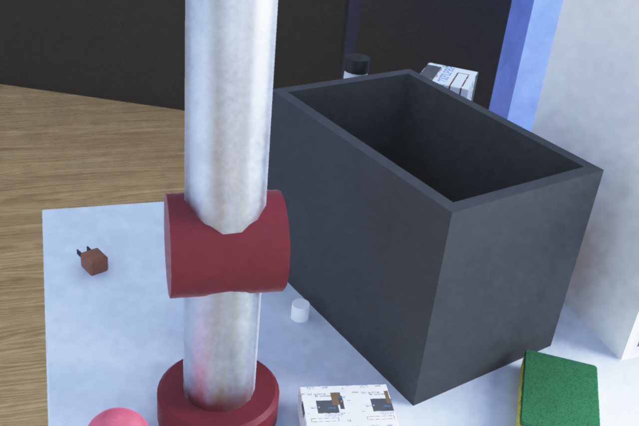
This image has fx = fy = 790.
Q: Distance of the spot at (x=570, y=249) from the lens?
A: The scene depth at the spot at (x=570, y=249) is 80.7cm.
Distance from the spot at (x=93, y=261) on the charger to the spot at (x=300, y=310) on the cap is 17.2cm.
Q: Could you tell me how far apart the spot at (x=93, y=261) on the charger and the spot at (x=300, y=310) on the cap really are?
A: As the crow flies, the spot at (x=93, y=261) on the charger to the spot at (x=300, y=310) on the cap is 17.2cm.
